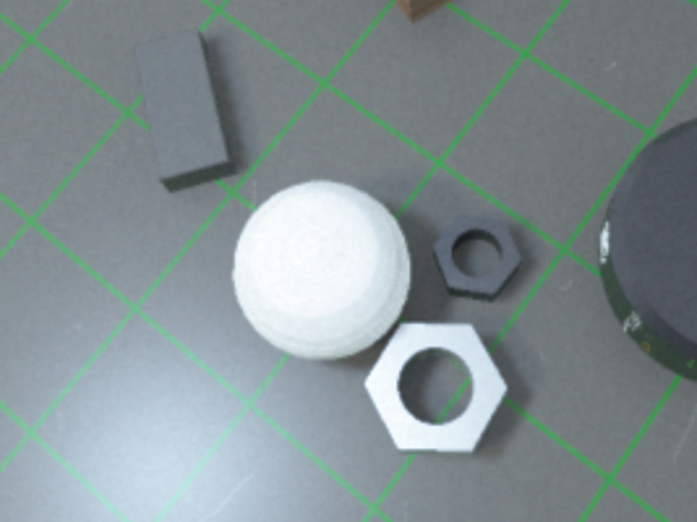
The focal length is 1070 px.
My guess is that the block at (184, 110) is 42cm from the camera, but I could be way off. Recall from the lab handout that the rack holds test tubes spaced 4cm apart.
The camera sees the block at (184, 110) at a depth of 38cm.
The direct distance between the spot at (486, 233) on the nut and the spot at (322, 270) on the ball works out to 7cm.
